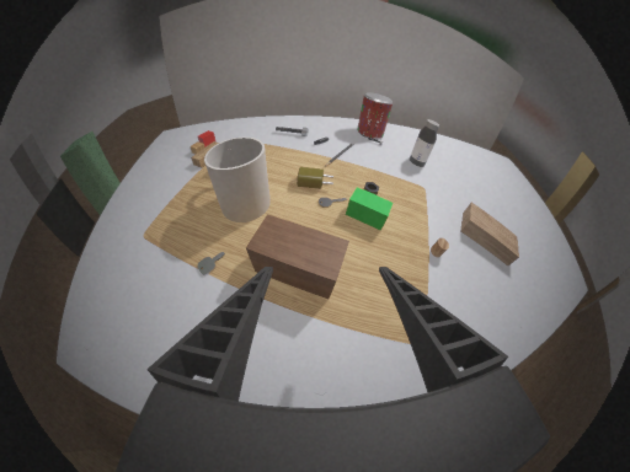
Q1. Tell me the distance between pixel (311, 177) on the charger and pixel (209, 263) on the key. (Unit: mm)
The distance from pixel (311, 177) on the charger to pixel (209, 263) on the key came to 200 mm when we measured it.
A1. 200 mm

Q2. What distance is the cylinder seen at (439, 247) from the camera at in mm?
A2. about 263 mm

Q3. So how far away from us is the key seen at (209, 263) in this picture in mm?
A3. about 244 mm

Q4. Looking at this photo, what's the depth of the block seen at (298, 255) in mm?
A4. about 203 mm

